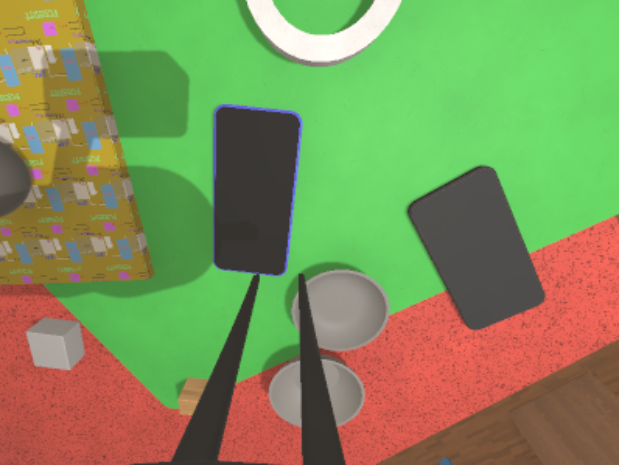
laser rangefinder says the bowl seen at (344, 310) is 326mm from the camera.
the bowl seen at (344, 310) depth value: 326mm
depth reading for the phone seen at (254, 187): 273mm
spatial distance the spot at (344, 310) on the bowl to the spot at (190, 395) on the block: 207mm
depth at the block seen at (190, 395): 341mm
